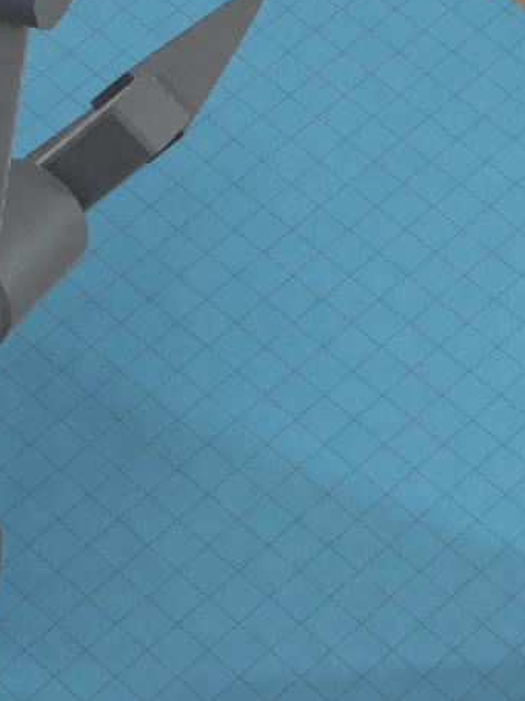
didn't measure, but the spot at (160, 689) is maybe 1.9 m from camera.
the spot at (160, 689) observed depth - 1.5 m
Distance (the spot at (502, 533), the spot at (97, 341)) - 0.2 m
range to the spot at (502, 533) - 1.5 m
